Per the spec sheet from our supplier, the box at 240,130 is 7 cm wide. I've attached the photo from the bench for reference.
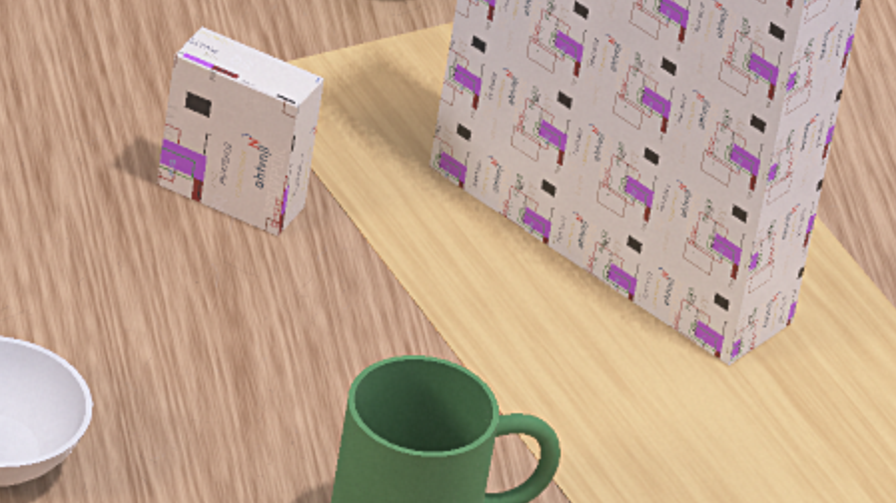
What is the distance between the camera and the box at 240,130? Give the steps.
True span ≈ 7.0 cm, as given
Opposite edges: (168, 101), (310, 161)
Span in pixels = √((310 − 168)² + (161 − 101)²) = 154 px
Focal length ≈ 6740 px
Distance = focal length × true span / span in pixels = 6740 × 7.0 / 154 = 306.4 cm
